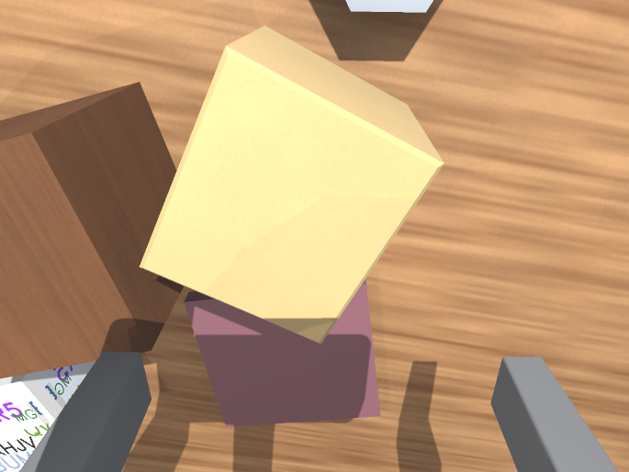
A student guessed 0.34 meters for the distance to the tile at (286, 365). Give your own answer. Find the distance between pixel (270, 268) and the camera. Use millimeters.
The camera is 105 mm from pixel (270, 268).
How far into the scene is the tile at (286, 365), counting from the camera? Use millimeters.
The camera is 185 mm from the tile at (286, 365).
